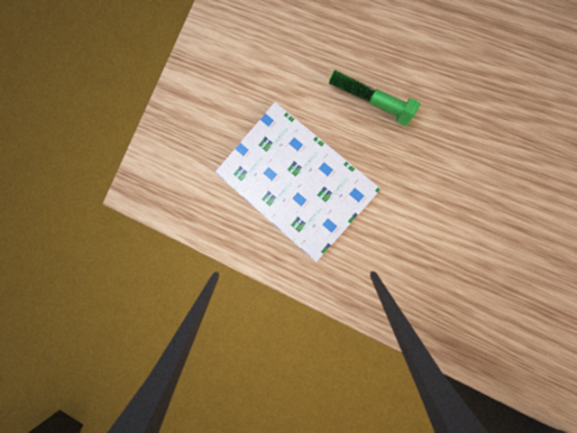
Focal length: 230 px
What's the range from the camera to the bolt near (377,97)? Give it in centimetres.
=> 30.6 centimetres.
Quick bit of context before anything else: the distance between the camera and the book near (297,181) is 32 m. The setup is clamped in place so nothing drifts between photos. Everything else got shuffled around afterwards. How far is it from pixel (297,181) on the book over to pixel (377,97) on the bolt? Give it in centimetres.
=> 15.2 centimetres.
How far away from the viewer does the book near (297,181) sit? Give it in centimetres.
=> About 32.3 centimetres, going by the photo. Is 32 m a typo?
